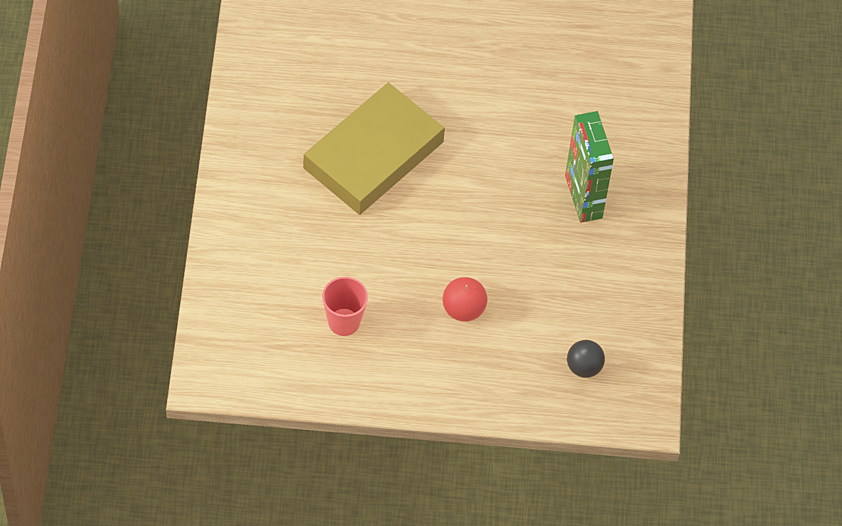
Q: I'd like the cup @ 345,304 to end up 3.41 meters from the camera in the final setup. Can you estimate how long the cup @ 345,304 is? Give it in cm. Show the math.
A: Depth ≈ 420.0 cm
Endpoints: (345, 277), (345, 335)
Size in pixels = 335 - 277 = 58 px
Focal length ≈ 2820 px
Actual size = depth · size in pixels / focal length = 420.0 · 58 / 2820 = 8.6 cm
